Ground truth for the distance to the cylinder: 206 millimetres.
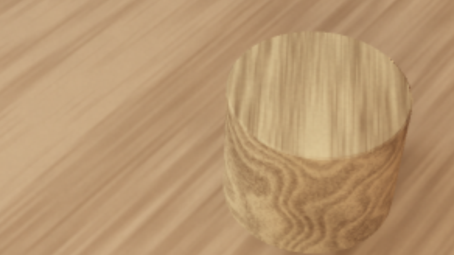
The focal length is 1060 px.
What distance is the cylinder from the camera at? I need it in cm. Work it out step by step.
Depth ≈ 20.6 cm (as stated)
Answer: 20.6 cm
